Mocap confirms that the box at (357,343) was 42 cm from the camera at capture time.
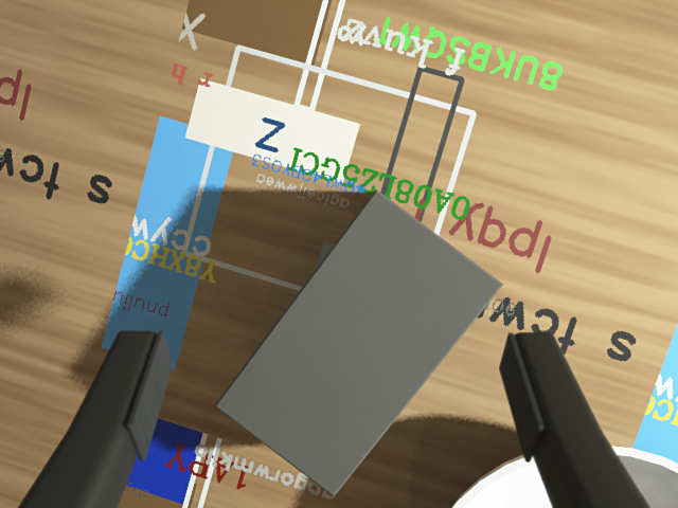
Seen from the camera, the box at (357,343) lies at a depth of 42 cm.
